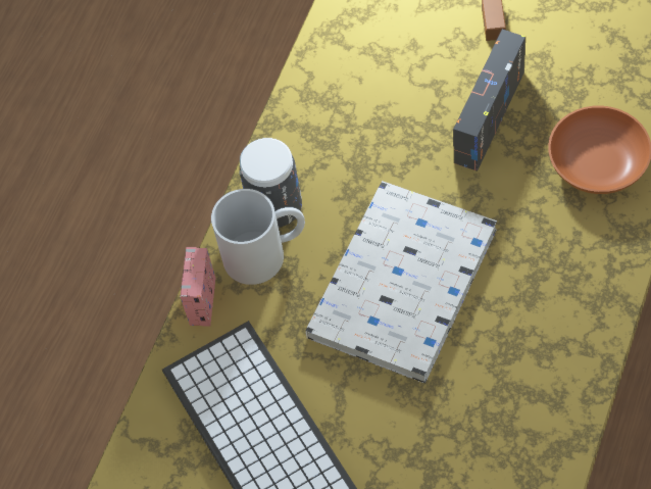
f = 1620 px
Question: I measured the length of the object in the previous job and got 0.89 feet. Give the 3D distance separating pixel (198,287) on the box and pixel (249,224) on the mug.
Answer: 0.5 feet

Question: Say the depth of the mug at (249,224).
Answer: 7.2 feet

